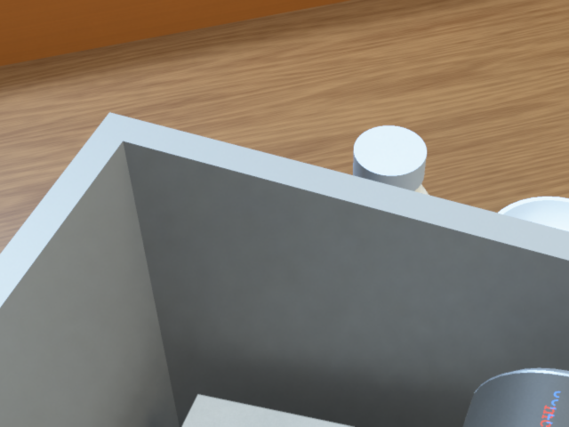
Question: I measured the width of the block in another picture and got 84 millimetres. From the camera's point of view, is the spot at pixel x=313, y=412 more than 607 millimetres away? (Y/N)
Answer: N.

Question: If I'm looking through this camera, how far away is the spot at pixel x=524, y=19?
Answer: 776 millimetres.

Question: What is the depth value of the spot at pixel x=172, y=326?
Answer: 450 millimetres.

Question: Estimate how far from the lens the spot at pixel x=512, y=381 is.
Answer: 323 millimetres.

